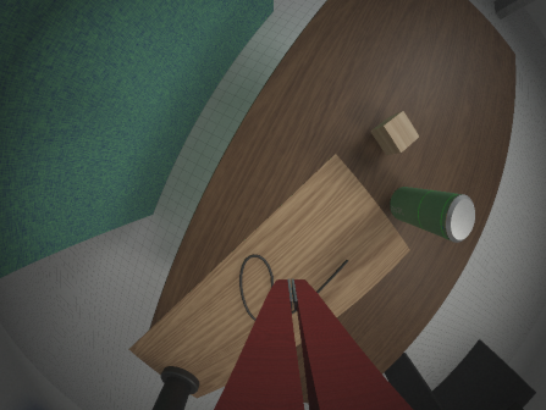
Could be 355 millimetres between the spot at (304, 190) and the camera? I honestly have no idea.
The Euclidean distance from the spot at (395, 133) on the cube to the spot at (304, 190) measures 149 millimetres.
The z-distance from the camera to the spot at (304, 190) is 299 millimetres.
